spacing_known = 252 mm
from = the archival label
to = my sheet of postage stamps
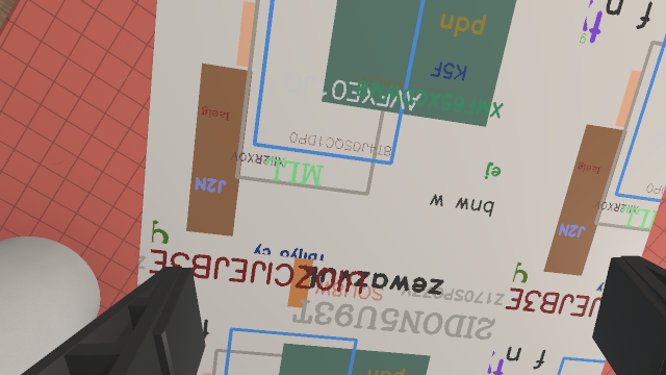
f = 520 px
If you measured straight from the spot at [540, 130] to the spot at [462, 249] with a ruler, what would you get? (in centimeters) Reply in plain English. It comes to 5.7 cm.
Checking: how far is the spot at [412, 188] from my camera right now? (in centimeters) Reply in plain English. Close to 20.6 cm.
